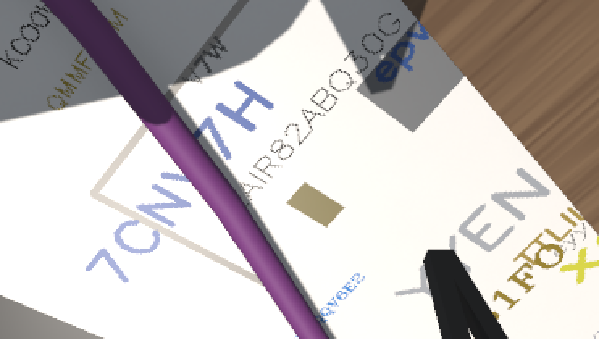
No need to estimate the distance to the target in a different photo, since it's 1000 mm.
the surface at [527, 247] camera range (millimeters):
193
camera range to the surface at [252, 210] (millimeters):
159
